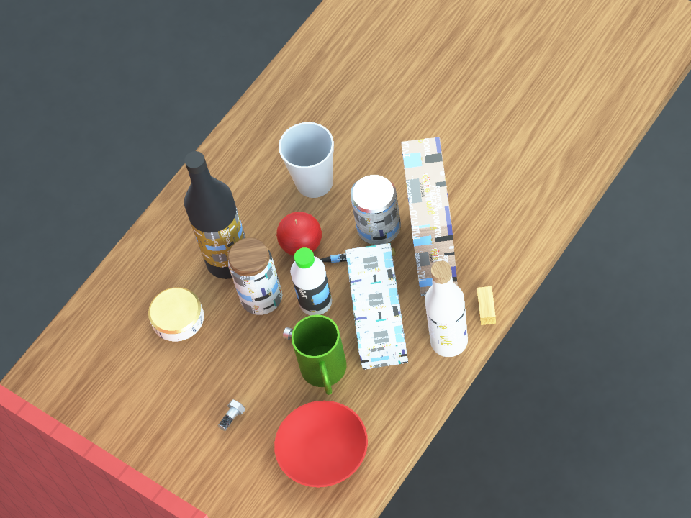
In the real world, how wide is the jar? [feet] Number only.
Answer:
0.2
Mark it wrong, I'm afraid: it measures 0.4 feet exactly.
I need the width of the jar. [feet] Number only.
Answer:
0.4
